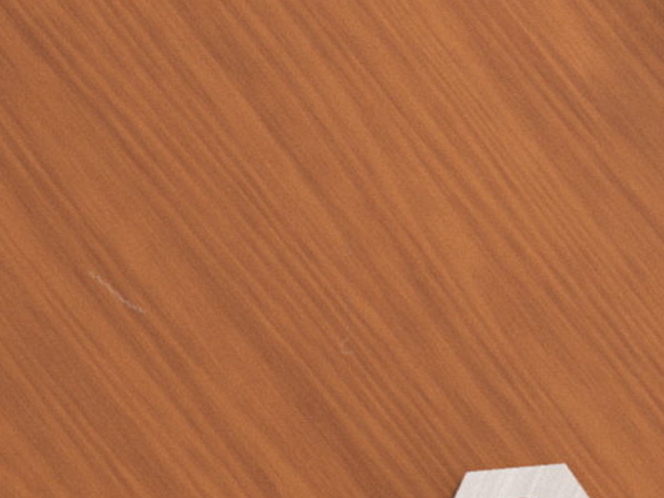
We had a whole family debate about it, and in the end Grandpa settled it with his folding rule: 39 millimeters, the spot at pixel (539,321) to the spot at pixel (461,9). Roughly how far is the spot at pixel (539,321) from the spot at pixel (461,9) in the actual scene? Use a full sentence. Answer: Taking depth into account, the spot at pixel (539,321) and the spot at pixel (461,9) are 39 millimeters apart.
